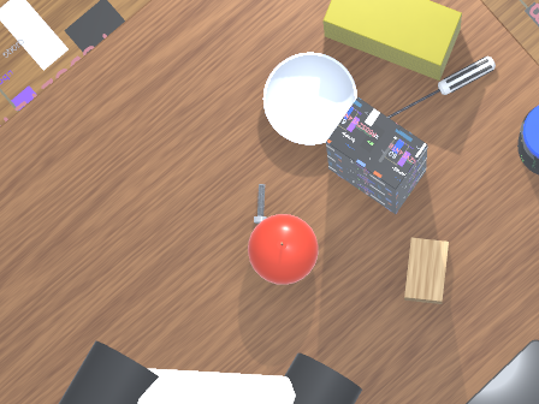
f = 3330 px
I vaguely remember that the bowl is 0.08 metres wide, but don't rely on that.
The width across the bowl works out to 0.1 metres.
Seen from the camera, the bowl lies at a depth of 3.83 metres.
